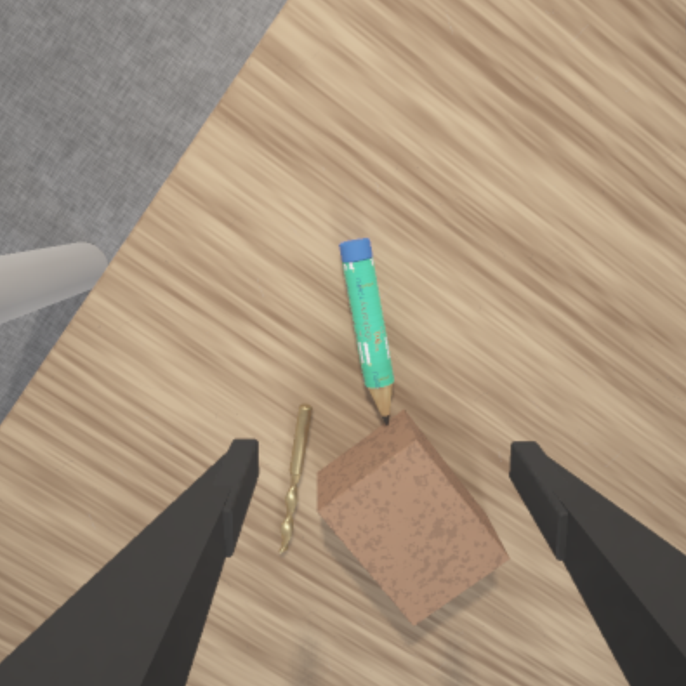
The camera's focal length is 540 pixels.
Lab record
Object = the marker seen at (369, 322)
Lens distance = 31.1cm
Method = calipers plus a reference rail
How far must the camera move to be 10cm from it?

That comes to 21.1cm.

